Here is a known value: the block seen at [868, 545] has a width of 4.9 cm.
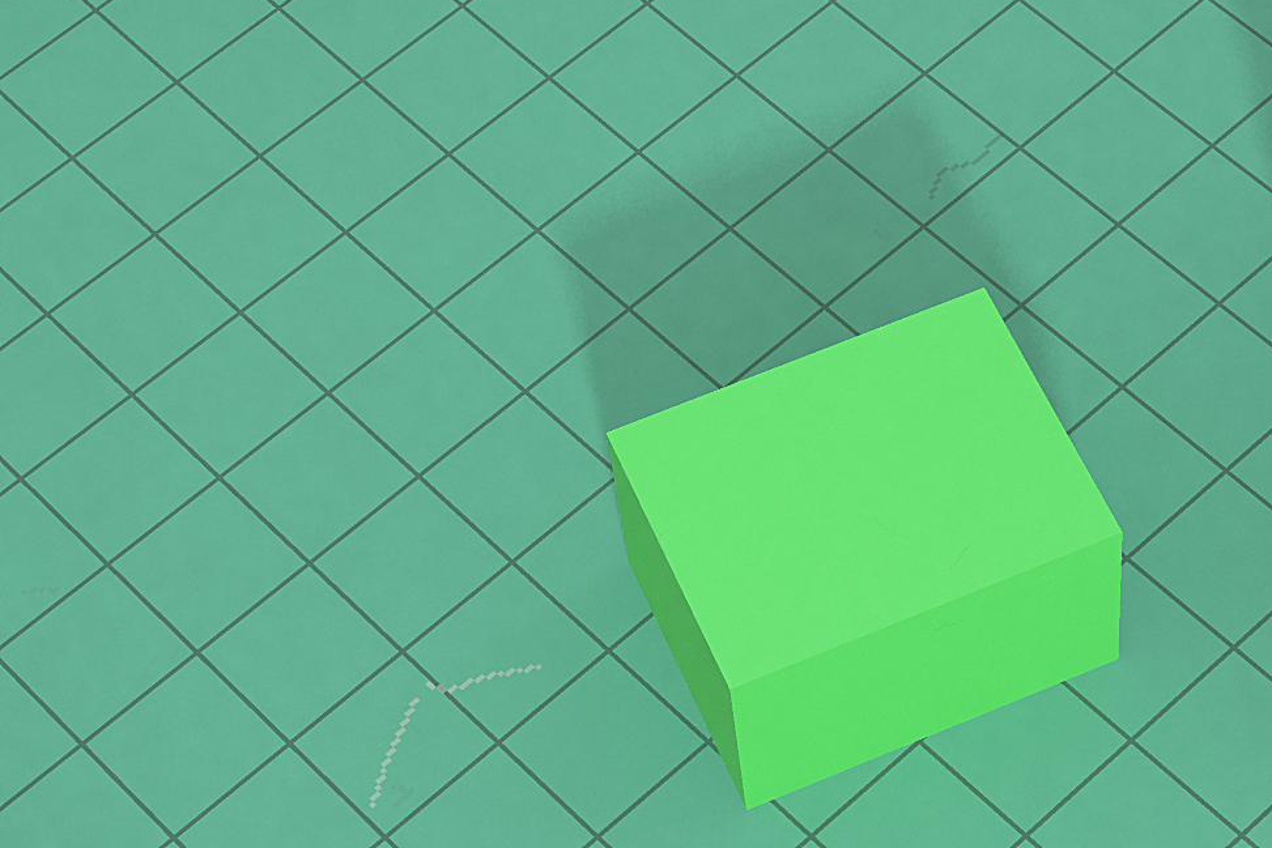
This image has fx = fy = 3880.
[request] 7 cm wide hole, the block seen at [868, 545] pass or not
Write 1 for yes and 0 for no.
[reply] 1
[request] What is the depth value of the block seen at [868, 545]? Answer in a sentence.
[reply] It's 40 cm away.
